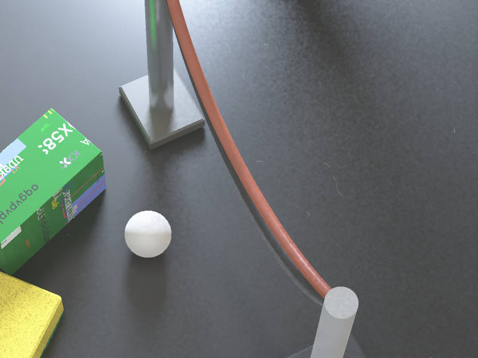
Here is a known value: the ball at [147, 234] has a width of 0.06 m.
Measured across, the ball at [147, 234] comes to 0.06 m.
